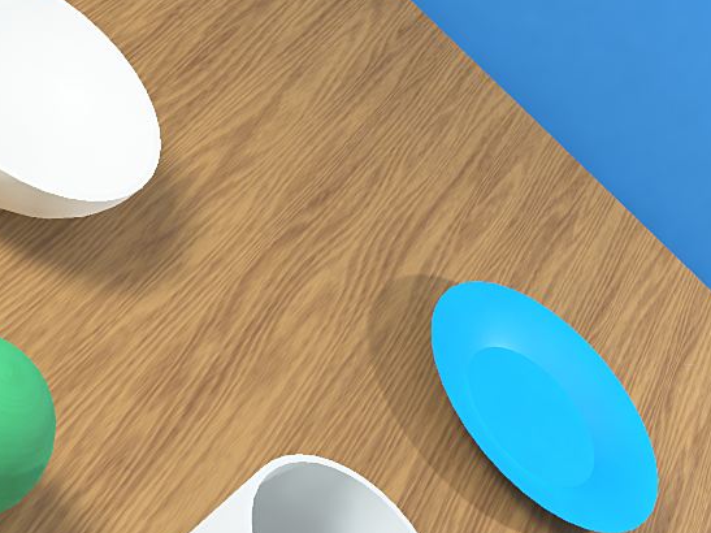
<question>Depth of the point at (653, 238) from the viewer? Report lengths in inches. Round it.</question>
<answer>46 inches</answer>
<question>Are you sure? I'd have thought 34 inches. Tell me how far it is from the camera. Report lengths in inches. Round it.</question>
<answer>46 inches</answer>
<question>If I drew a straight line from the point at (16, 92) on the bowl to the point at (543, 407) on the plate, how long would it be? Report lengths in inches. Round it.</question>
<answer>12 inches</answer>
